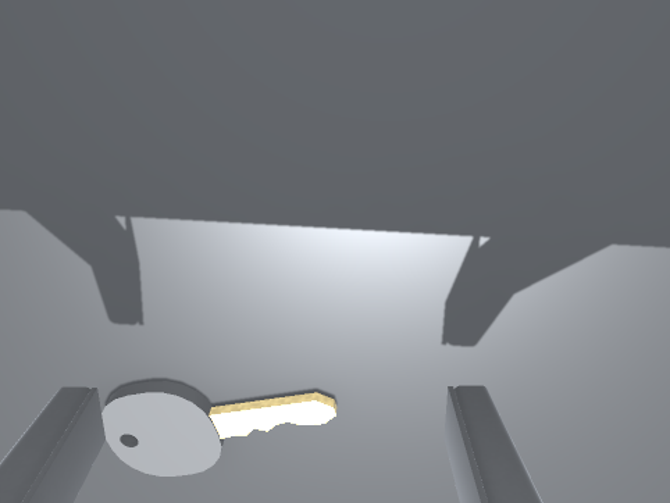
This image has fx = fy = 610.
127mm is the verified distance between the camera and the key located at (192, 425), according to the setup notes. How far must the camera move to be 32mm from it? 95mm
